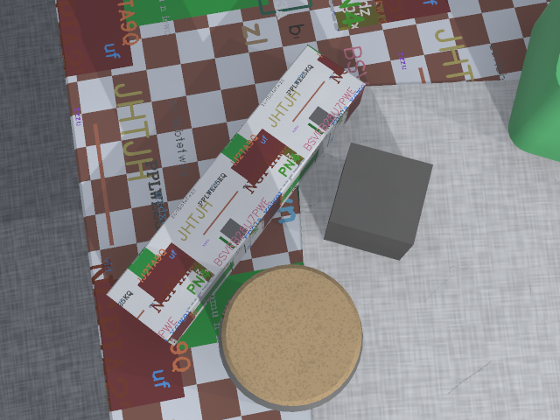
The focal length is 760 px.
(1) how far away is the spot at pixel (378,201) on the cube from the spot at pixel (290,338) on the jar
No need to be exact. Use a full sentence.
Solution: The distance from the spot at pixel (290,338) on the jar to the spot at pixel (378,201) on the cube is 0.13 m.
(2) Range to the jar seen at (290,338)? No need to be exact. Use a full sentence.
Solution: The scene depth at the jar seen at (290,338) is 0.33 m.
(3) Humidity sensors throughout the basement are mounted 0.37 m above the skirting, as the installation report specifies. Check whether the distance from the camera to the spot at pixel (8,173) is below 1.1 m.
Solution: nope
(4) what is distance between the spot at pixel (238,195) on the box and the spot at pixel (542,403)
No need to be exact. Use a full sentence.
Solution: A string stretched from the spot at pixel (238,195) on the box to the spot at pixel (542,403) would measure 0.22 m.
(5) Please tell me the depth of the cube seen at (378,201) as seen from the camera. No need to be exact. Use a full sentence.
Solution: Measured from the camera, the cube seen at (378,201) is 0.43 m away.
